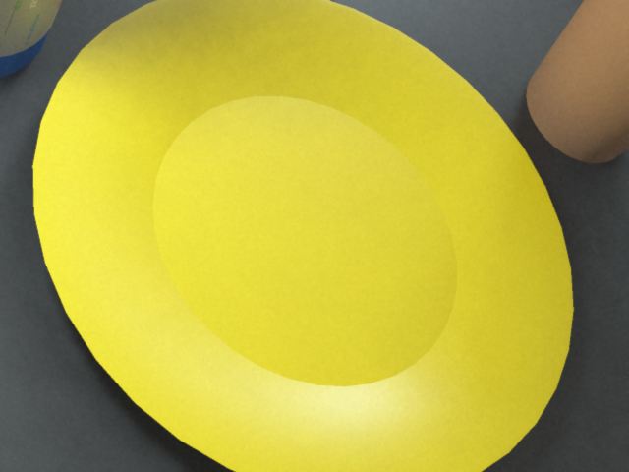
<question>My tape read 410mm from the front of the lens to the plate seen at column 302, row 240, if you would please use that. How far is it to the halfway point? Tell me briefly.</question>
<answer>That would be 205mm.</answer>
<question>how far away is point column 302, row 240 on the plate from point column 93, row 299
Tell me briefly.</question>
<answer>72mm</answer>
